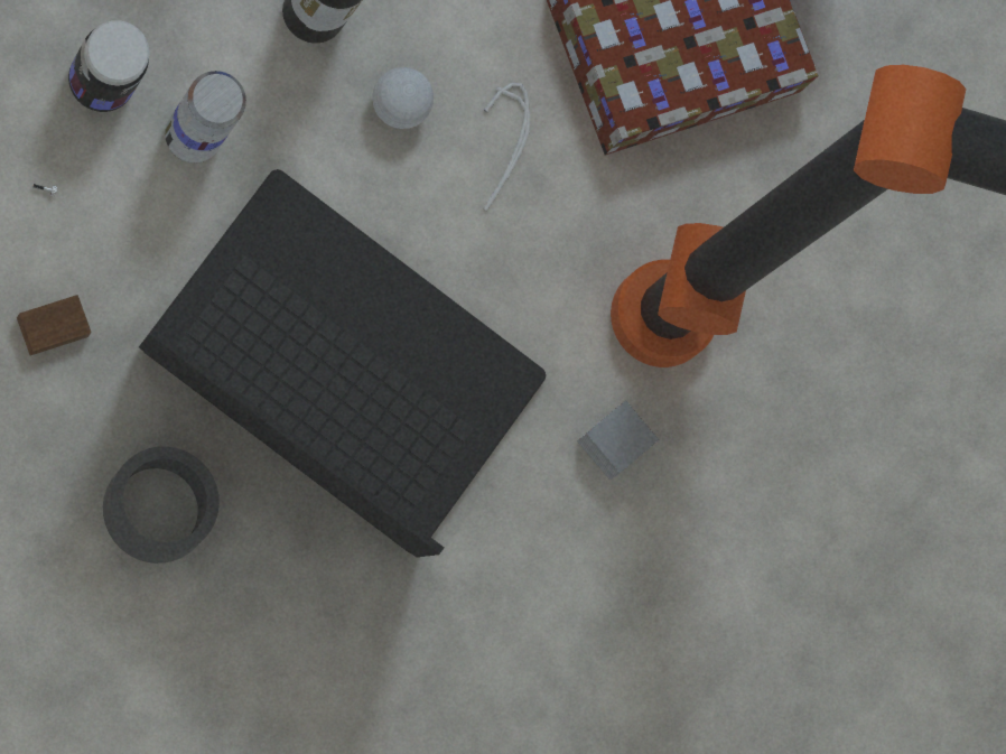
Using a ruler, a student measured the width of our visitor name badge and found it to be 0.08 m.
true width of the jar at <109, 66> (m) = 0.06
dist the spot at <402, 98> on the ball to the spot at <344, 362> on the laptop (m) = 0.25
